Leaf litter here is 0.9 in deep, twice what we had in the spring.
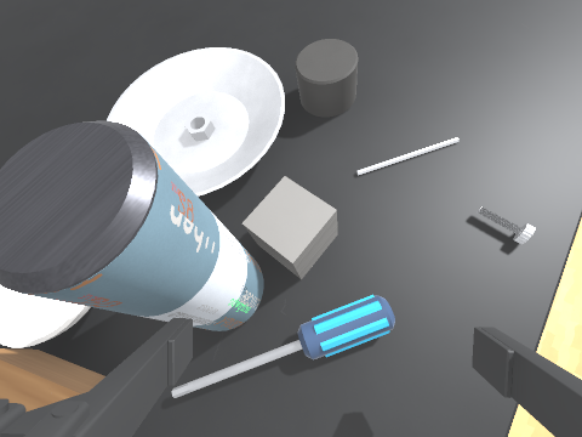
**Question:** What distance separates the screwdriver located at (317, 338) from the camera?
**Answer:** 6.4 in

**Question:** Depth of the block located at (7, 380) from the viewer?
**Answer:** 6.2 in

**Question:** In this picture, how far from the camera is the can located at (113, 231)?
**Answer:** 2.9 in

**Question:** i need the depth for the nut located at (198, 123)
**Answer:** 10 in

